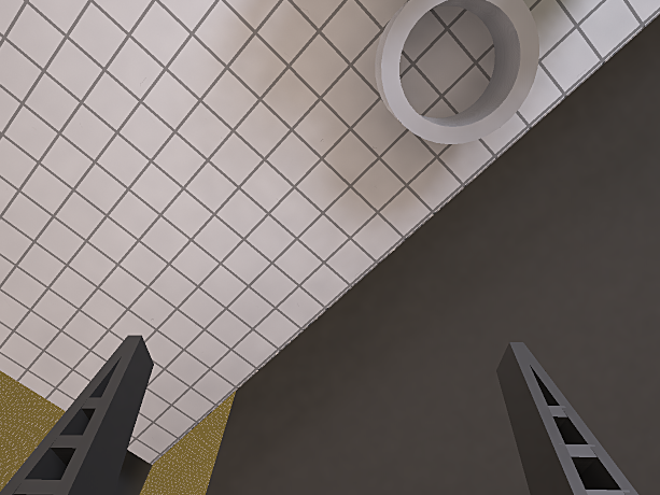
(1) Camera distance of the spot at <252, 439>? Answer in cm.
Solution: 52.8 cm
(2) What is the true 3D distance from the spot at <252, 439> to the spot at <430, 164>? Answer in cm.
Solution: 38.5 cm
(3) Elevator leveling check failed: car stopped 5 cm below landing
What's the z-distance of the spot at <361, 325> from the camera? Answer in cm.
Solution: 51.5 cm
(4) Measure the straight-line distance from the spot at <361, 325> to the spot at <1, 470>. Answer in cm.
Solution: 178 cm
